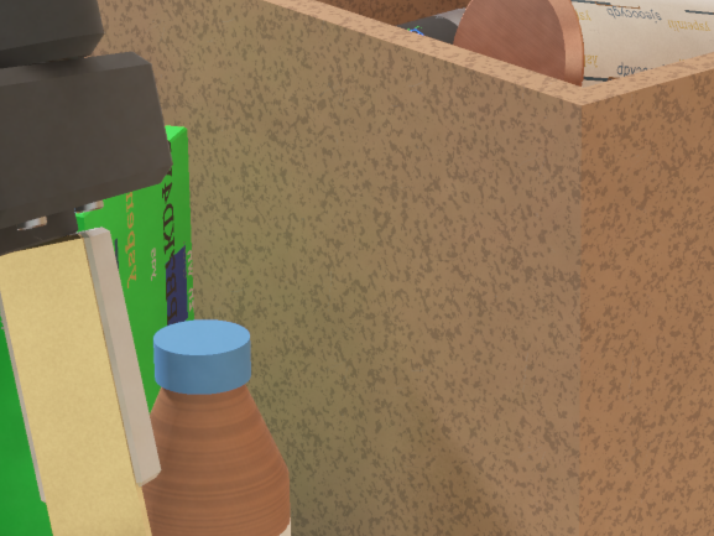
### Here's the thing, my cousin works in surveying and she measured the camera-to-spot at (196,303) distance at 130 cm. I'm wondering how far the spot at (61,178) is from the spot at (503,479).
62.2 cm

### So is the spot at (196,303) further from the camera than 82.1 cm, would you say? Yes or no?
Yes

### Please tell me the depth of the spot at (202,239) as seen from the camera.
128.7 cm

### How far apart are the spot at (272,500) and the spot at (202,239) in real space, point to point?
20 cm

